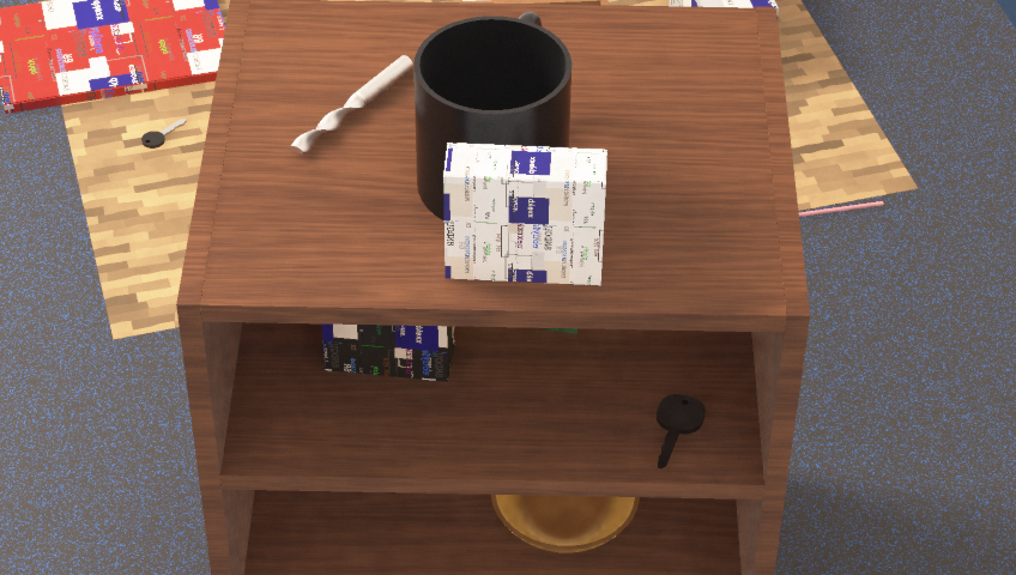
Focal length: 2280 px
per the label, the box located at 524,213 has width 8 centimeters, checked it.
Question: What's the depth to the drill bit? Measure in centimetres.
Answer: 128 centimeters.

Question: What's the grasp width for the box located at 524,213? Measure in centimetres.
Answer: 8 centimeters.

